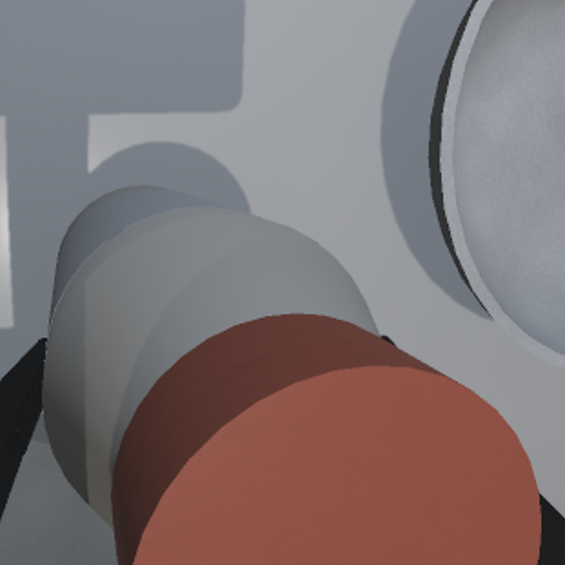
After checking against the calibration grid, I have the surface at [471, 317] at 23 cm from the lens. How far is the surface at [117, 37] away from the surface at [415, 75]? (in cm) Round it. approx. 10 cm
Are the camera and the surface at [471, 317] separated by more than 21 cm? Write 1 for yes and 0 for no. 1
